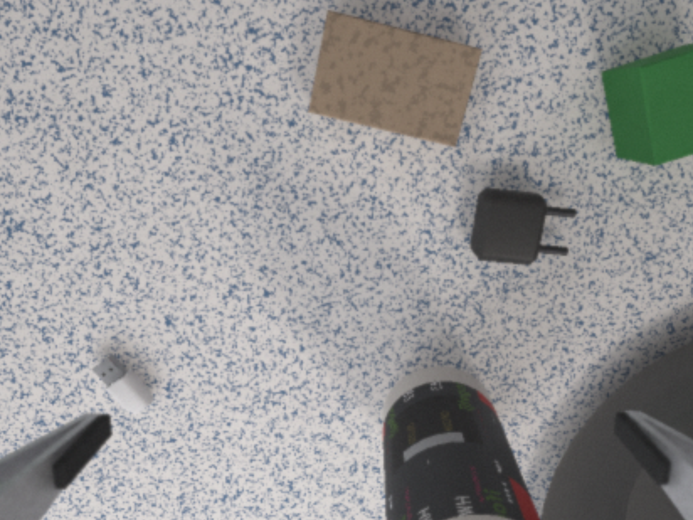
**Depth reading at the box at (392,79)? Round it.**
Roughly 8 inches from the viewpoint.

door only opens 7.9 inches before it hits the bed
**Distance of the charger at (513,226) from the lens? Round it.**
Somewhere near 9 inches.

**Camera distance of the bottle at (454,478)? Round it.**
Depth: 8 inches.

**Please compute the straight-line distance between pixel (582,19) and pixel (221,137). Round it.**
Roughly 7 inches.

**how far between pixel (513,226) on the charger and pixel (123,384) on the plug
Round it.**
Looks like 8 inches.

